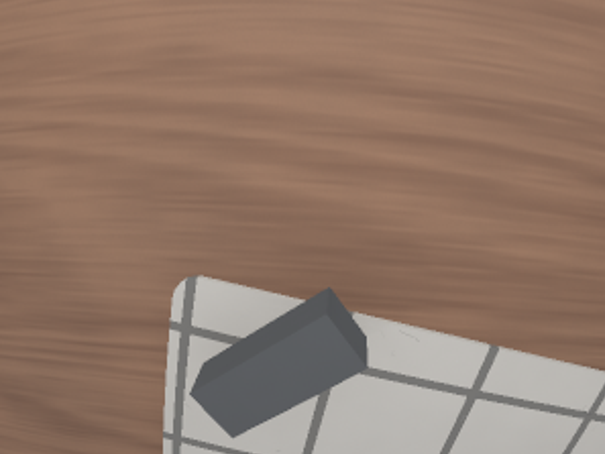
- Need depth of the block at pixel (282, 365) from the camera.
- 16.9 centimeters
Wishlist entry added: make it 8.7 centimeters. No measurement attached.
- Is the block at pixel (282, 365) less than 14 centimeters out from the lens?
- no
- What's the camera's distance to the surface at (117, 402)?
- 21.2 centimeters
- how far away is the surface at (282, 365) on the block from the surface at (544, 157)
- 11.5 centimeters
